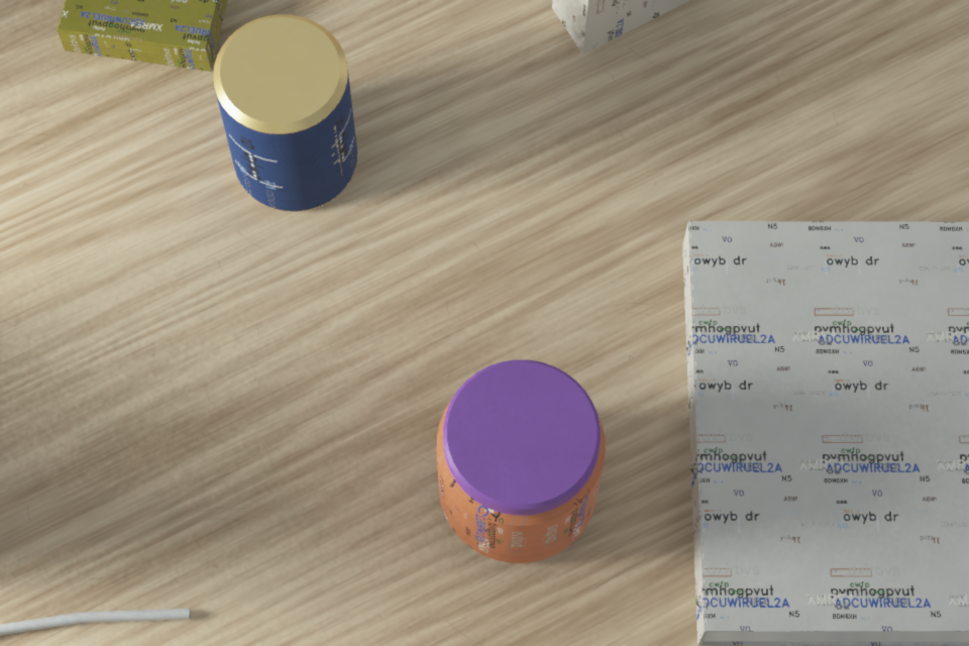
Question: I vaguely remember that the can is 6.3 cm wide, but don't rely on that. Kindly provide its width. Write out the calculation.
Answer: Depth: about 113.5 cm
Opposite edges: (223, 121), (352, 105)
Span in the image = sqrt((352 - 223)^2 + (121 - 105)^2) = 130 px
Focal length: about 2050 px
Actual span = depth * span in the image / focal length = 113.5 * 130 / 2050 = 7.2 cm
